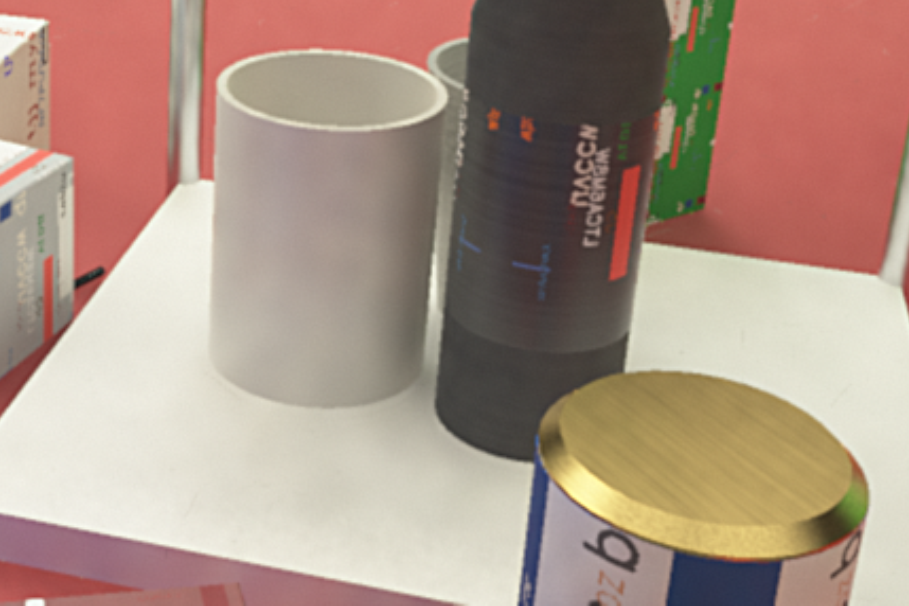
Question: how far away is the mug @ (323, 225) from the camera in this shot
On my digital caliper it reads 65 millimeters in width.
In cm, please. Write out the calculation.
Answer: Physical span ≈ 6.5 cm (your figure)
Endpoints: (213, 225), (436, 234)
Span in pixels = √((436 − 213)² + (234 − 225)²) = 223 px
Focal length ≈ 1620 px
Distance = focal length × physical span / span in pixels = 1620 × 6.5 / 223 = 47.2 cm
